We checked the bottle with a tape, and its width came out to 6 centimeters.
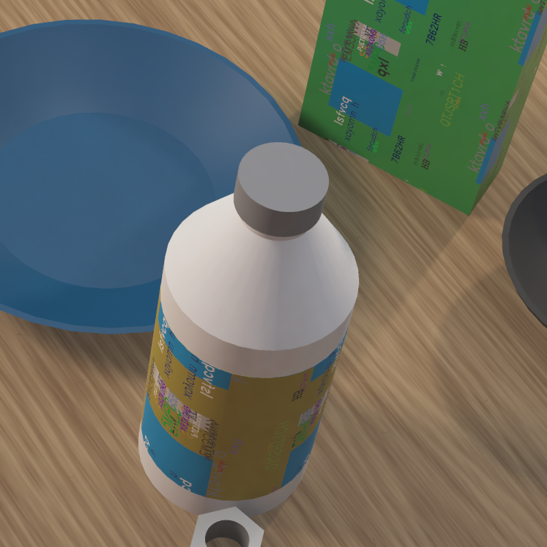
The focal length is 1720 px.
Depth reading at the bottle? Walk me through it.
Real span = 6.0 cm (from the question)
Endpoints: (155, 315), (342, 344)
Apparent span = √((342 − 155)² + (344 − 315)²) = 189 px
Distance from the camera = focal length × real span / apparent span = 1720 × 6.0 / 189 = 54.6 cm
